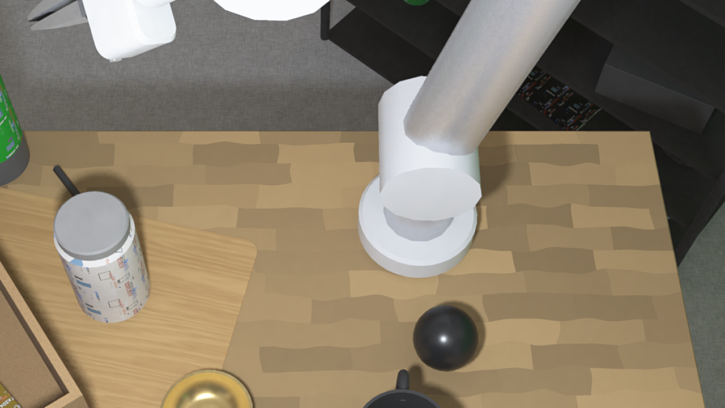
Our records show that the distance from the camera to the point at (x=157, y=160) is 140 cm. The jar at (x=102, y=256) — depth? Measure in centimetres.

114.6

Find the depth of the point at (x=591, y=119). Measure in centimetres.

224.6

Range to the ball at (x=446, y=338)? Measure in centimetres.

120.9

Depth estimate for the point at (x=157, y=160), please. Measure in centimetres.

140

